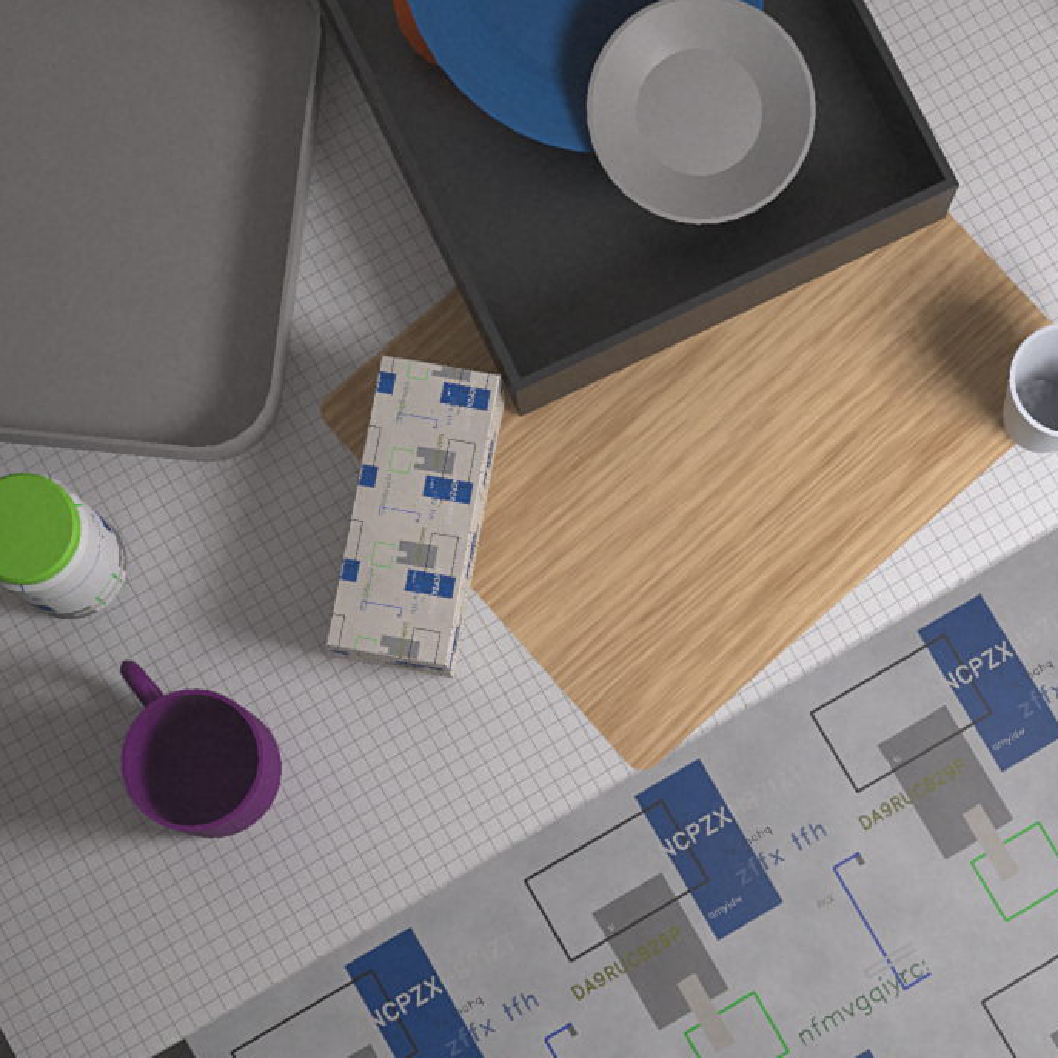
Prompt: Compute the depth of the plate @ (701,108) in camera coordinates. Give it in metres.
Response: 1.66 metres

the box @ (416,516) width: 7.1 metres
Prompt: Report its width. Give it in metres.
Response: About 0.08 metres, going by the photo. Is 7.1 metres a typo?

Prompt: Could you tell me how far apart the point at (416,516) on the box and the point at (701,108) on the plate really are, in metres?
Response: 0.31 metres

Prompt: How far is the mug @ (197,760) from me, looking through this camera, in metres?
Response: 1.64 metres

